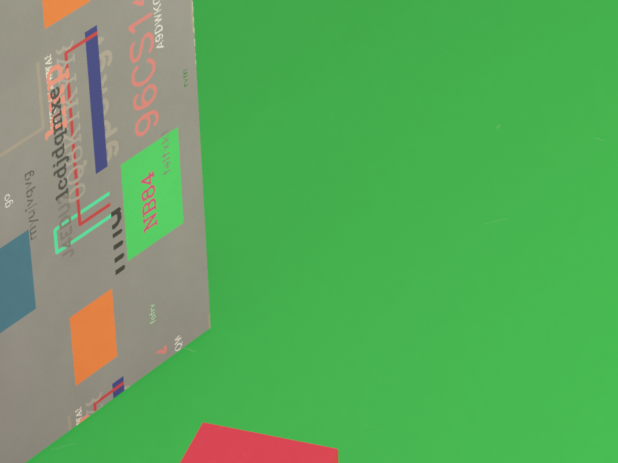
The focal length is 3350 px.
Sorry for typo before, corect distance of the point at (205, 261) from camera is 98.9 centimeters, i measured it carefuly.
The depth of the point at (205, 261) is 98.9 centimeters.
